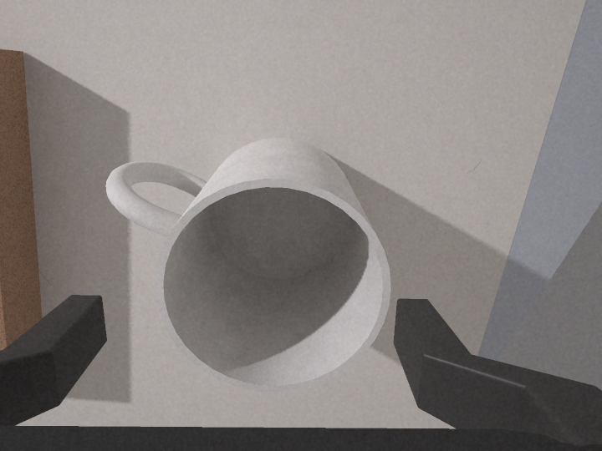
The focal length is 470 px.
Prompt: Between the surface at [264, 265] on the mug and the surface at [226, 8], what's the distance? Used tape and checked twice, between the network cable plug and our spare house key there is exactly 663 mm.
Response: approximately 142 mm

